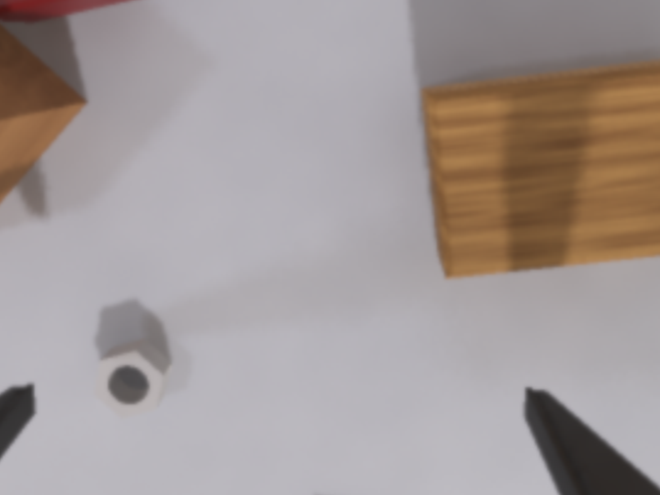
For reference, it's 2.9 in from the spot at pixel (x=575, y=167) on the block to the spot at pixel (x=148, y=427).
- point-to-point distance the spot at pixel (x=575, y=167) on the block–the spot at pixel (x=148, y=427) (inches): 2.9
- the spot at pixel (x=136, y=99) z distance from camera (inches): 4.2
